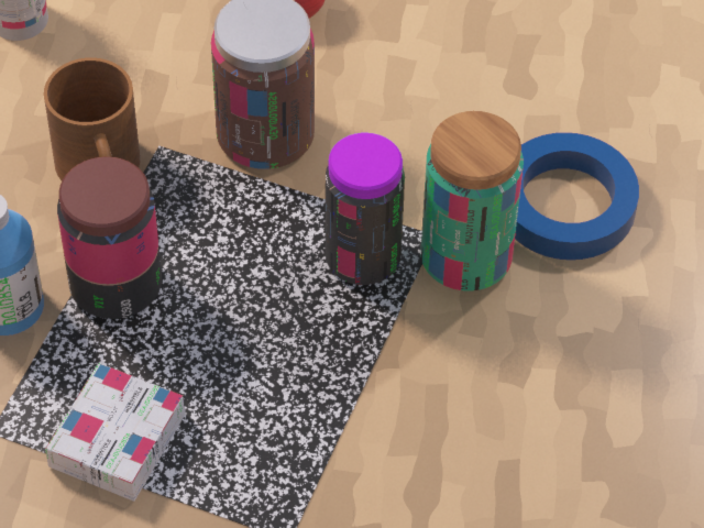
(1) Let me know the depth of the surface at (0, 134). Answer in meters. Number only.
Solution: 1.9
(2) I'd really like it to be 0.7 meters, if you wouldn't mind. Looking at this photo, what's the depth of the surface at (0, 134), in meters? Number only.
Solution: 1.9
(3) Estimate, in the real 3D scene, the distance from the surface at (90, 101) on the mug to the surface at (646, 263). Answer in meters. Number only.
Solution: 0.5
